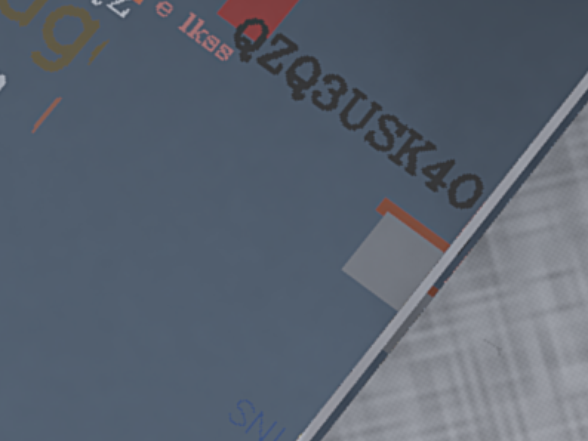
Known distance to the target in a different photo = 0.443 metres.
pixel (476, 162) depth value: 0.663 metres.
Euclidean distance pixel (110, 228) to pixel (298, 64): 0.045 metres.
